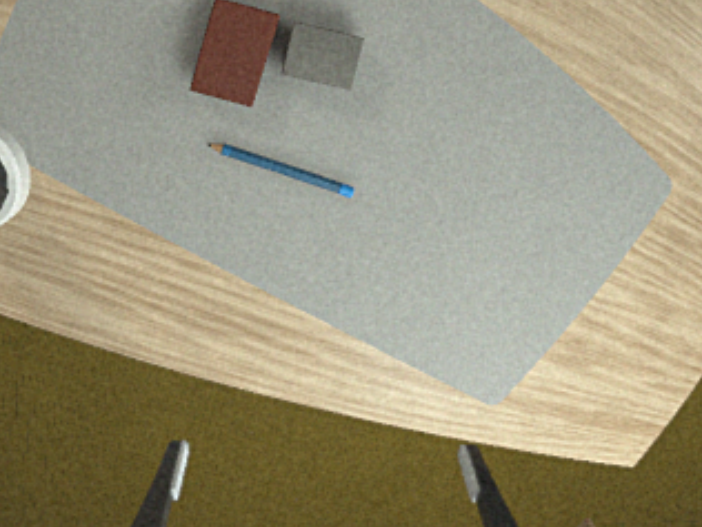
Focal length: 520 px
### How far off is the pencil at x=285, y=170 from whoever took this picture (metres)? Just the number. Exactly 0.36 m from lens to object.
0.36

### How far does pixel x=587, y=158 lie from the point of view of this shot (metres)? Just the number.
0.389

